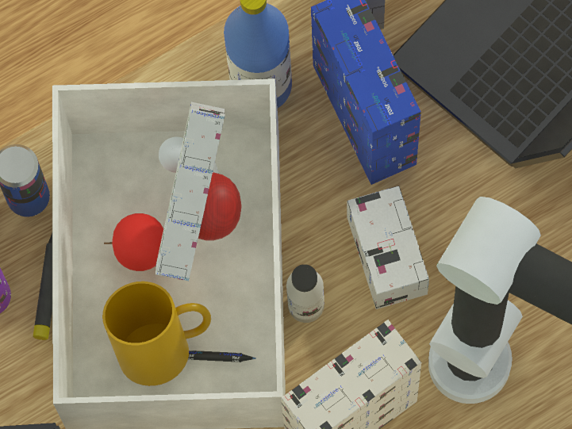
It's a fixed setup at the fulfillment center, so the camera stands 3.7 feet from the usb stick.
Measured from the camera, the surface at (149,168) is 10.8 feet away.
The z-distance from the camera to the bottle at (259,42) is 10.1 feet.
